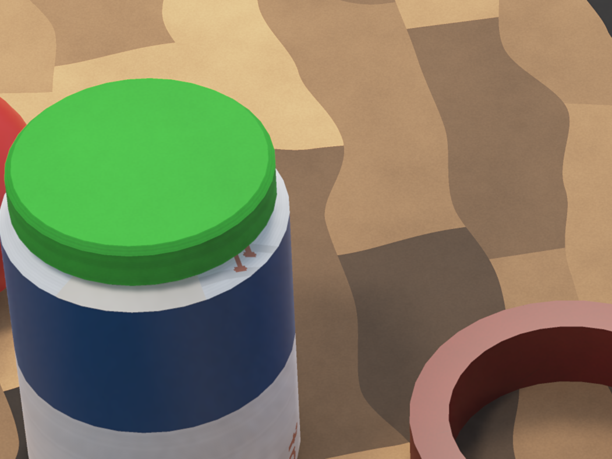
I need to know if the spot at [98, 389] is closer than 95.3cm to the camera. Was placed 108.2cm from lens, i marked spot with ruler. No.
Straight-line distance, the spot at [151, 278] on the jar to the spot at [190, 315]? 2.1cm.
